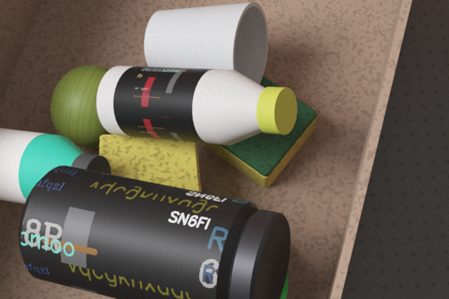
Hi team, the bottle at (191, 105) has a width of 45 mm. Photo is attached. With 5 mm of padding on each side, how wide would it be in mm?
That comes to 55 mm.
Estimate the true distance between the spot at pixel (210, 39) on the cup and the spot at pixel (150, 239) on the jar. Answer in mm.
I get 179 mm.
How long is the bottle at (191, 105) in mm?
130 mm.
